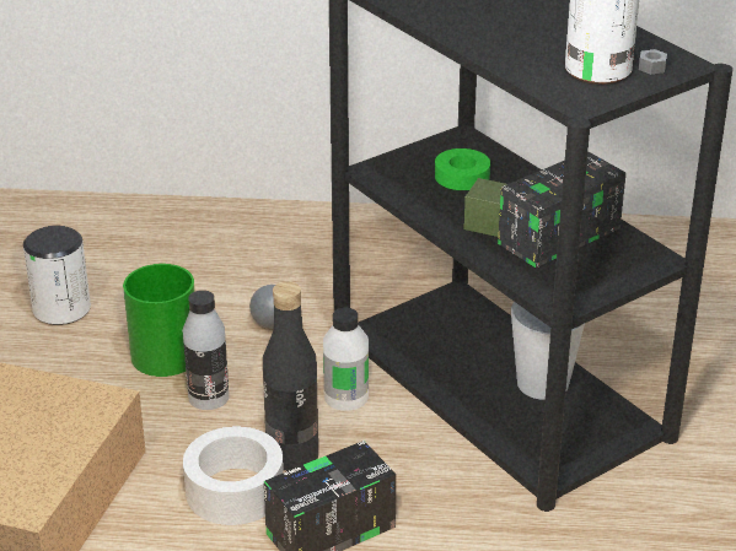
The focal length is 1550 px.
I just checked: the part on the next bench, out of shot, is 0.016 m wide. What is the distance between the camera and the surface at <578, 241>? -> About 1.51 m
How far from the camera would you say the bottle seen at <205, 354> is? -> About 1.81 m
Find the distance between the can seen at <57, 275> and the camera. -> About 1.95 m
